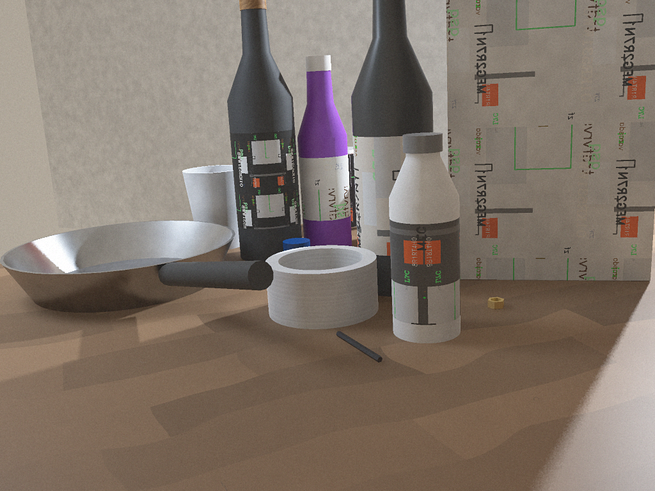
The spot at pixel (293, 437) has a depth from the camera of 391 mm.
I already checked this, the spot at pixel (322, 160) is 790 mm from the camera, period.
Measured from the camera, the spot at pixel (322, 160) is 790 mm away.
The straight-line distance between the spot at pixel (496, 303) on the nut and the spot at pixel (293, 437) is 263 mm.
